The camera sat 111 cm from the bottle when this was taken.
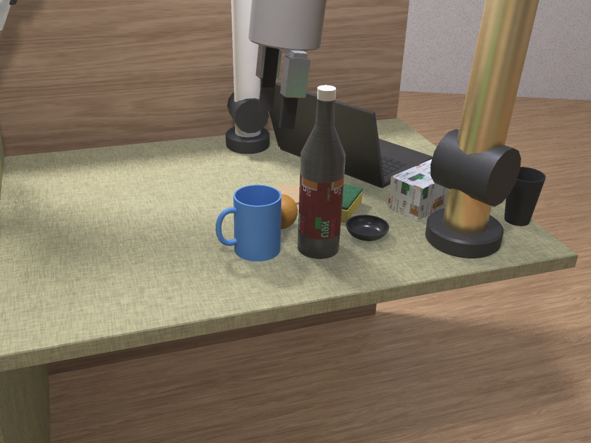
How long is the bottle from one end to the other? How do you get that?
Distance ≈ 111.0 cm (your figure)
Opposite edges: (319, 258), (325, 85)
Span in pixels = sqrt((325 - 319)^2 + (258 - 85)^2) = 173 px
Focal length ≈ 670 px
Actual span = distance * span in pixels / focal length = 111.0 * 173 / 670 = 28.7 cm
